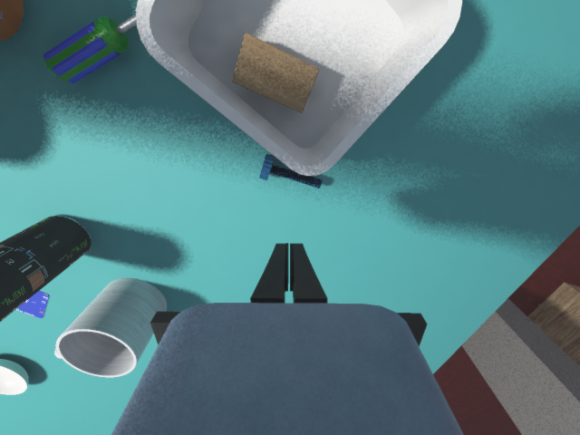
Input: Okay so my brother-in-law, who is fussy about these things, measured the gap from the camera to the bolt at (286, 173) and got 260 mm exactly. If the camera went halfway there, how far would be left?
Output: 130 mm.
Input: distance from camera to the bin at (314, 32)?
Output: ~216 mm.
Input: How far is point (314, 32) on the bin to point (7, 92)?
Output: ~298 mm.
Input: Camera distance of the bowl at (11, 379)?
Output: ~444 mm.
